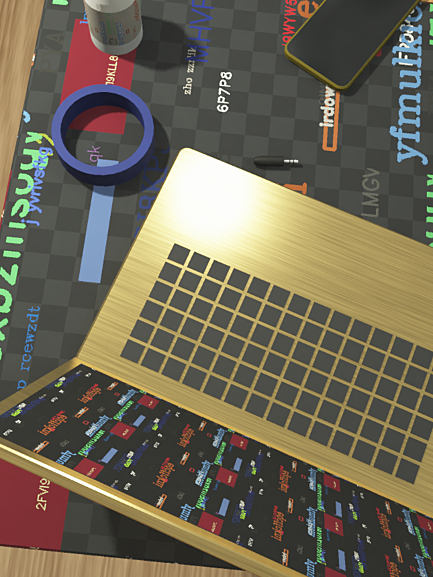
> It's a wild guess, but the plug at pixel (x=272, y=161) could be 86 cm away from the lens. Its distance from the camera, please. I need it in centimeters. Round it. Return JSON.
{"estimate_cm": 69}
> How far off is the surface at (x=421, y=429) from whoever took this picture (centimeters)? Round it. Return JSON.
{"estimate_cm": 62}
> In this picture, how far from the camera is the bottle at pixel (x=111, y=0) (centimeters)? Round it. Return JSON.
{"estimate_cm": 65}
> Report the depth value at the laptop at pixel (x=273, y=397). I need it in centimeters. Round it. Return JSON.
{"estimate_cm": 62}
